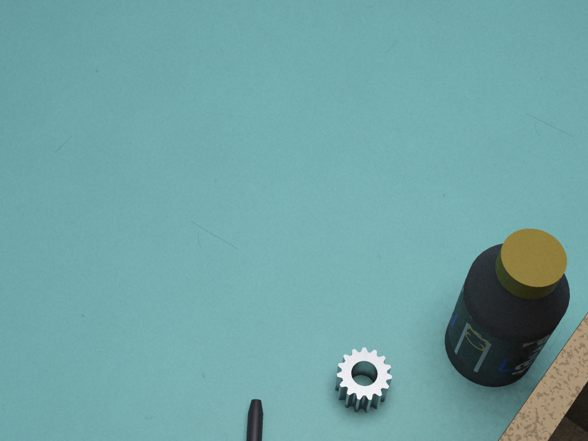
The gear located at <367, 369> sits 49.2 centimetres from the camera.
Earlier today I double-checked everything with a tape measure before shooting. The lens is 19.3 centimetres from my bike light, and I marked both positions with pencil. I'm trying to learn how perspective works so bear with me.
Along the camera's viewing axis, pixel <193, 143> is 57.6 centimetres out.
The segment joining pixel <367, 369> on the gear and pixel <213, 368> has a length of 8.4 centimetres.
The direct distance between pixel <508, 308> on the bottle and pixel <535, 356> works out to 5.9 centimetres.
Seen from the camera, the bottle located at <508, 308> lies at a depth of 42.9 centimetres.
